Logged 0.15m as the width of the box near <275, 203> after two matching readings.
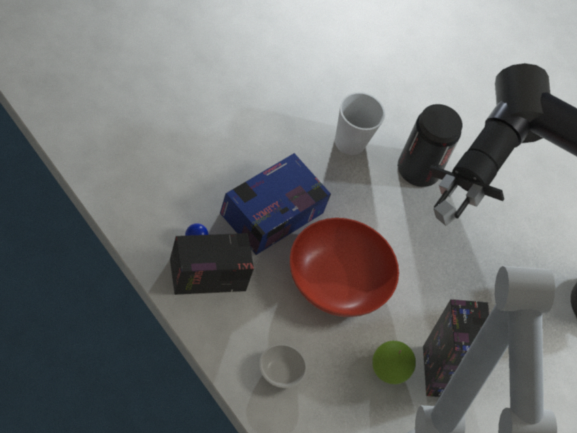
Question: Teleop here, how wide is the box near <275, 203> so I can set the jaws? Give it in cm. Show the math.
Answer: True size ≈ 15.0 cm, as given
Answer: 15.0 cm
